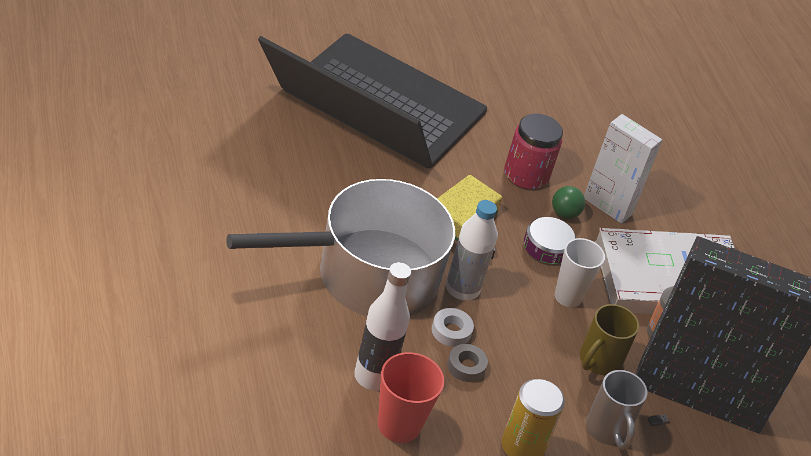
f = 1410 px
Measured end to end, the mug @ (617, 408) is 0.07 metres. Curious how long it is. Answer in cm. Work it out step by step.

Actual size = 7.0 cm (your figure)
Answer: 7.0 cm
